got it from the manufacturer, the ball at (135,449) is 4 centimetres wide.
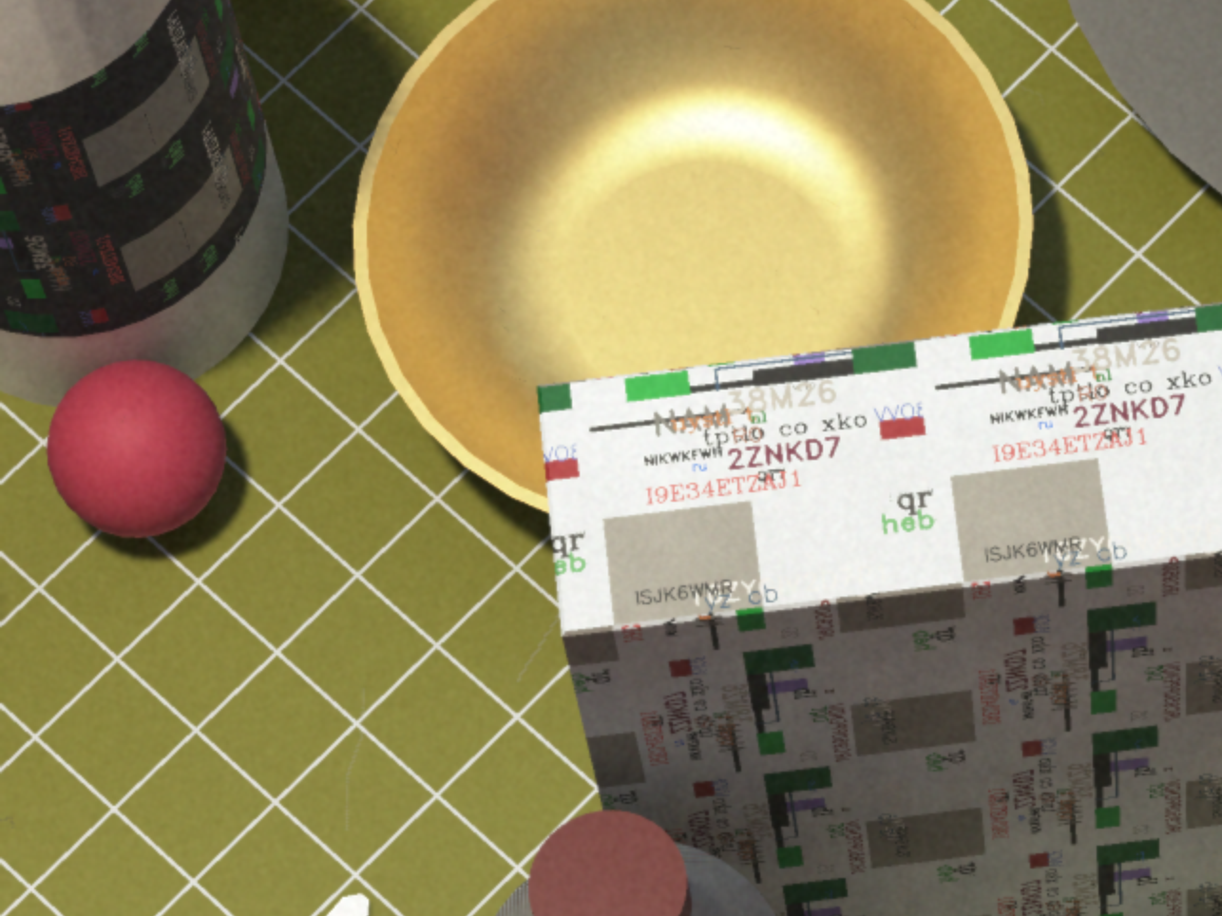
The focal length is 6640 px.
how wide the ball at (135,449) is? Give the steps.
Actual span = 4.0 cm, as given
No estimate is needed, so the answer is 4.0 cm.
